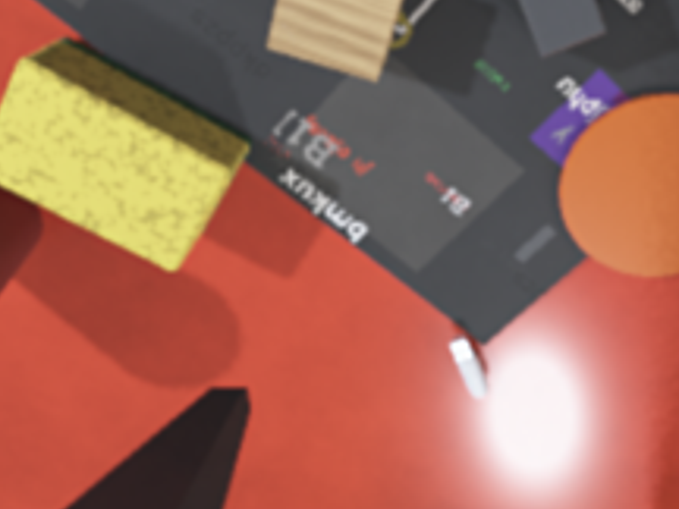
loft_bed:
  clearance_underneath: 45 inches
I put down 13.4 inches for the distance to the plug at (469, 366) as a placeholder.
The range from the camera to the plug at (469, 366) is 16.9 inches.
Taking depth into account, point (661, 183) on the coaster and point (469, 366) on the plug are 5.7 inches apart.
